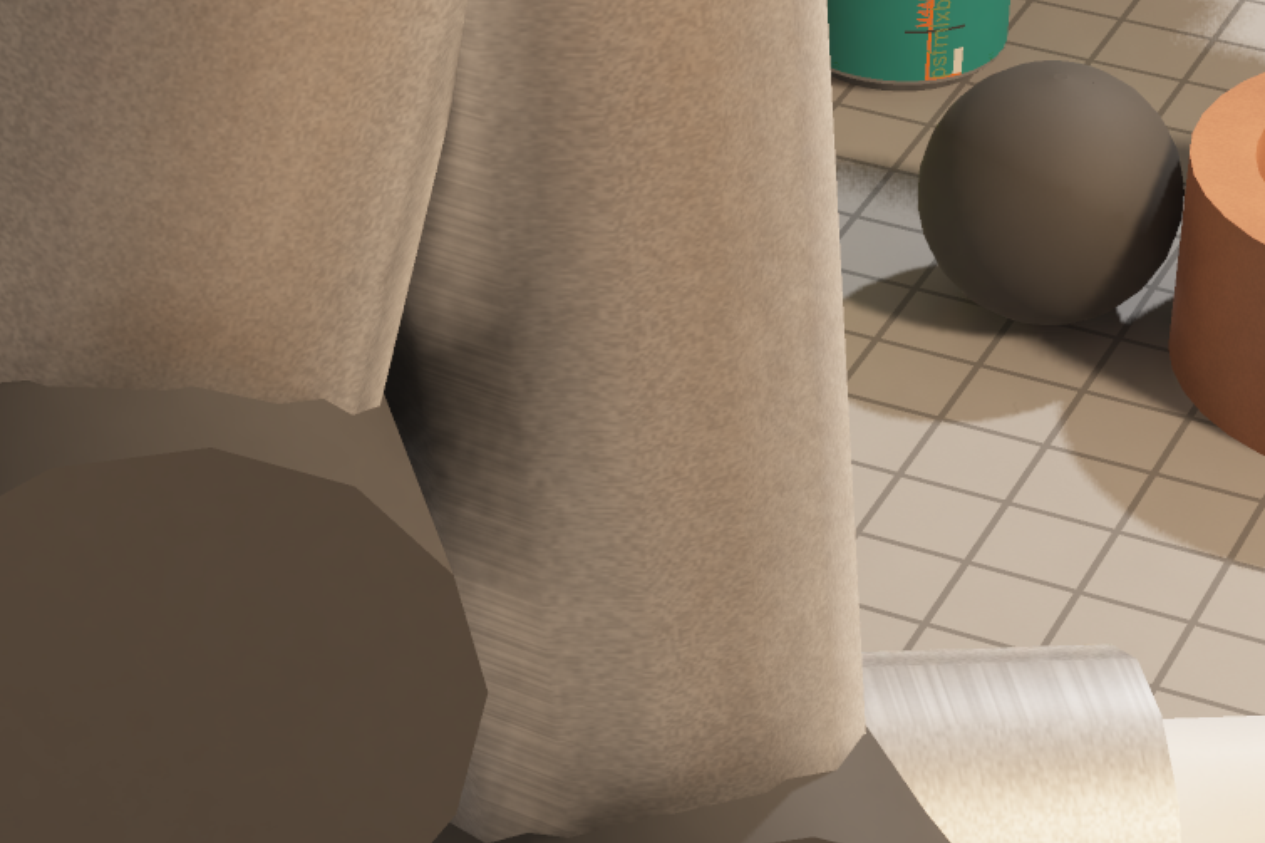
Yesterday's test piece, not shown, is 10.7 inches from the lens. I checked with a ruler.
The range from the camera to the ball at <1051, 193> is 35.1 inches.
